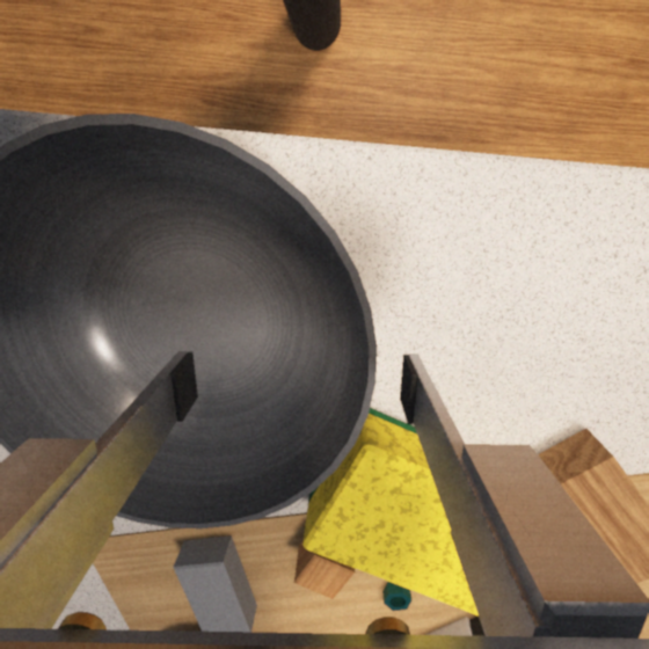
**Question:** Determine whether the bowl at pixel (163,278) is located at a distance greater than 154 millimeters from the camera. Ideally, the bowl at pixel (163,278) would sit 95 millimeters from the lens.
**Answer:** Yes.

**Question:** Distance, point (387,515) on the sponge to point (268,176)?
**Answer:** 163 millimeters.

